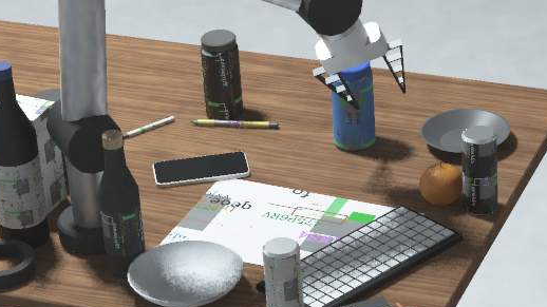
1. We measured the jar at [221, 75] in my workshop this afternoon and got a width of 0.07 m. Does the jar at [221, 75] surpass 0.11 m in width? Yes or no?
no
